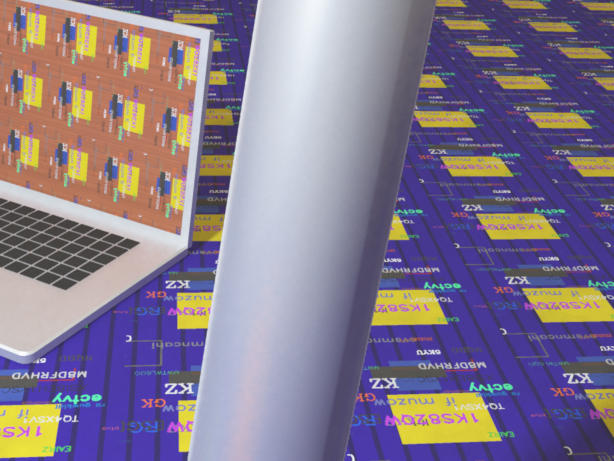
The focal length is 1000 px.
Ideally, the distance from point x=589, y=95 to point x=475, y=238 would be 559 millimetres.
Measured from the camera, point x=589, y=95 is 1525 millimetres away.
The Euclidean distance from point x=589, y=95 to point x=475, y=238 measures 561 millimetres.
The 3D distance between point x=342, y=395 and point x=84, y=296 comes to 530 millimetres.
